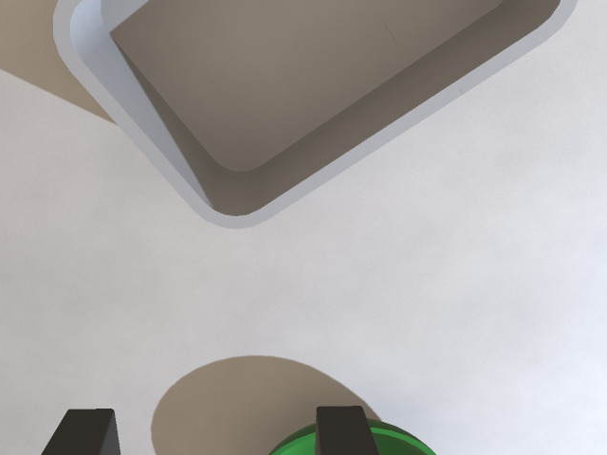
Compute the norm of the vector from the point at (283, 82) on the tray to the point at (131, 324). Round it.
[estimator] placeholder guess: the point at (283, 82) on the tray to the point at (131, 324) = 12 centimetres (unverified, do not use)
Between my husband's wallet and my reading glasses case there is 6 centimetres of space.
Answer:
about 13 centimetres
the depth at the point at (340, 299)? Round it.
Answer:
about 28 centimetres
